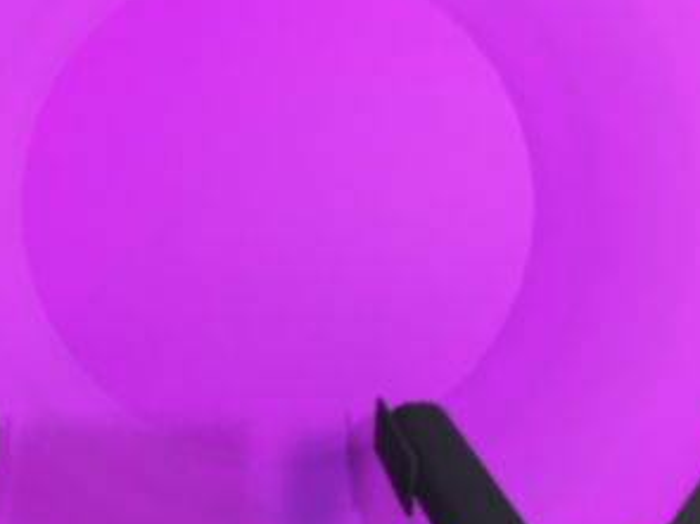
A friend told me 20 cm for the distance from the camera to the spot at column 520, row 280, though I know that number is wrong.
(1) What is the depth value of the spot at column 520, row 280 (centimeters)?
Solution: 18.5 cm
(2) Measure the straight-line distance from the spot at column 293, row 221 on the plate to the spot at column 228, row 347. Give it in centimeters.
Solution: 3.3 cm
